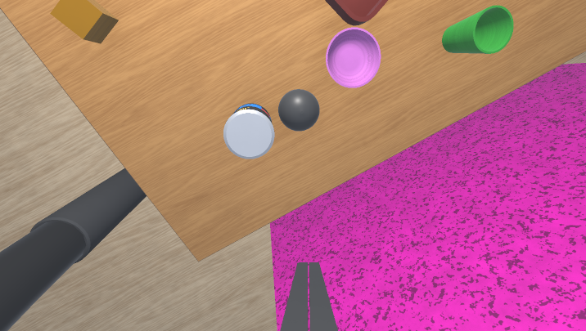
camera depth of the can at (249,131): 369 millimetres
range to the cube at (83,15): 382 millimetres
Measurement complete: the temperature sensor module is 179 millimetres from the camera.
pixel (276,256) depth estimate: 1079 millimetres
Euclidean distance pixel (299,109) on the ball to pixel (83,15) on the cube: 306 millimetres
